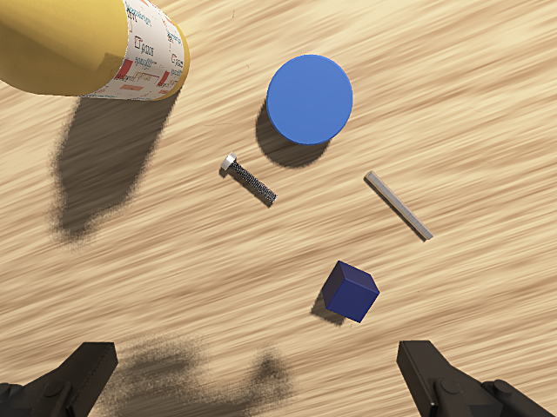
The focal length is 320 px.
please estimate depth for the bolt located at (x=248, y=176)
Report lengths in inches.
10

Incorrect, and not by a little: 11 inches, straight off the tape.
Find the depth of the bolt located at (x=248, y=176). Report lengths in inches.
11

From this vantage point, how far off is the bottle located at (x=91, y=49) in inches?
6

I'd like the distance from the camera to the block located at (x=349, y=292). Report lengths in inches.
11

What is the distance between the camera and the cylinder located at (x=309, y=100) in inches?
9

